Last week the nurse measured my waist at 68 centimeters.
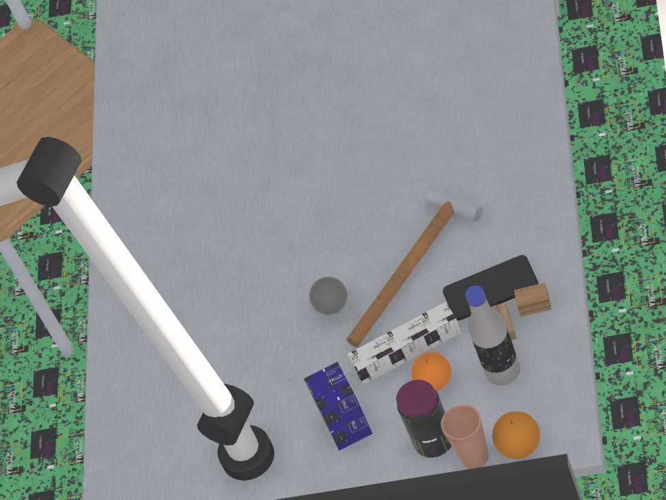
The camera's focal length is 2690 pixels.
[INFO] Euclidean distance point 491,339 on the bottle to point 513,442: 17 centimeters
